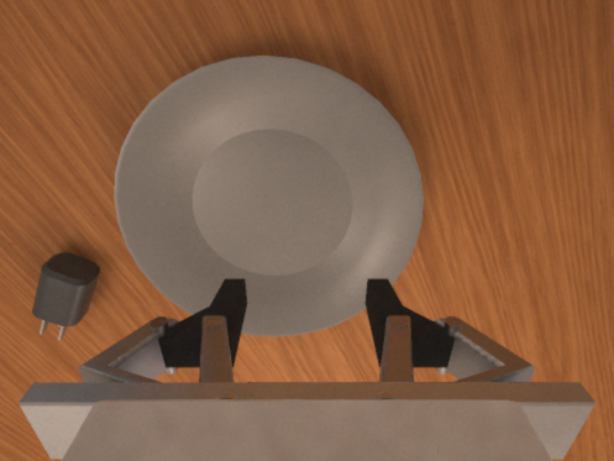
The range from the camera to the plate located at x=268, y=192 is 0.231 meters.
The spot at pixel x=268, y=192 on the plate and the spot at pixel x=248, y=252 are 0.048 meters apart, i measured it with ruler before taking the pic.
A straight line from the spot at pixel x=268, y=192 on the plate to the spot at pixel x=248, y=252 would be 0.048 meters long.
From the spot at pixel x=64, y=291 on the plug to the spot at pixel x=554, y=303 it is 0.356 meters.
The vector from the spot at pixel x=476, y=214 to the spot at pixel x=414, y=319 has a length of 0.167 meters.
